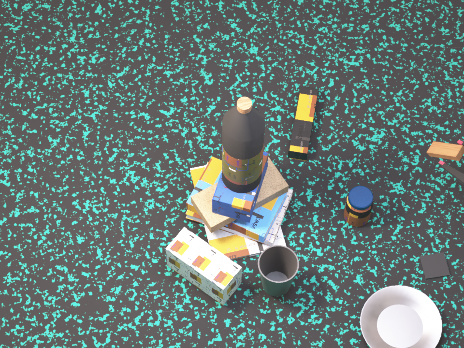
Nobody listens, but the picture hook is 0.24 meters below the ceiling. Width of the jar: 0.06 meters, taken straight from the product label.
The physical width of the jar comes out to 0.06 meters.
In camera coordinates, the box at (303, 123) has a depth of 3.05 meters.
